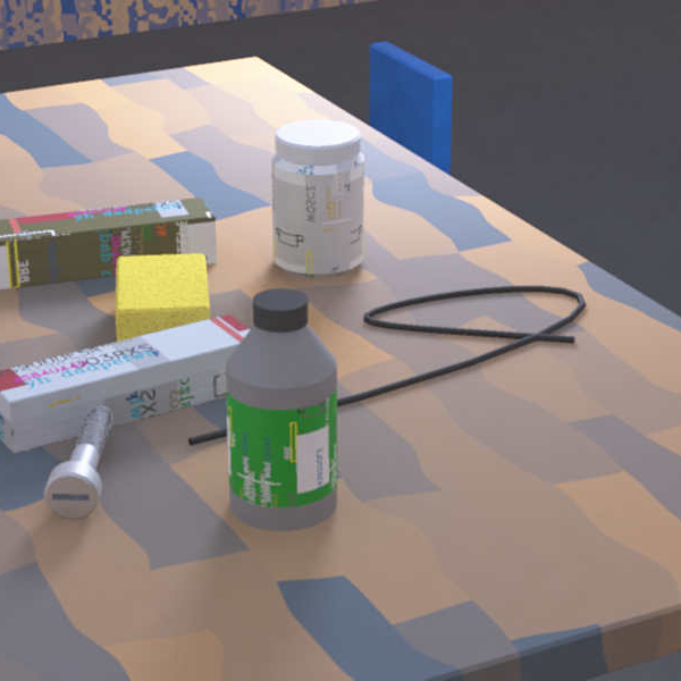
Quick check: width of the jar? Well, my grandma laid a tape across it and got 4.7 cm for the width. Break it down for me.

True span = 4.7 cm (your figure)
Answer: 4.7 cm
